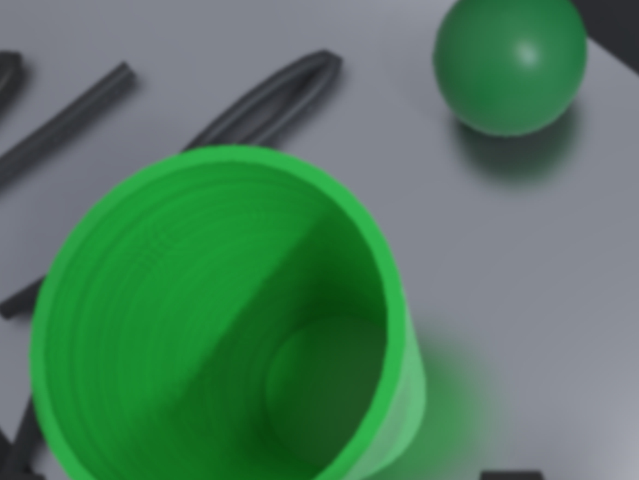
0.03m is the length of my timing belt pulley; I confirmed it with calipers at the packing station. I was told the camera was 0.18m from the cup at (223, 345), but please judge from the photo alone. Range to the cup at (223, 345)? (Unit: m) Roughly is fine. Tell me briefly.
Approximately 0.21m.

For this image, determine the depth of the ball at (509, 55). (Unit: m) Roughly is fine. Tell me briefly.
Estimated at 0.21m.

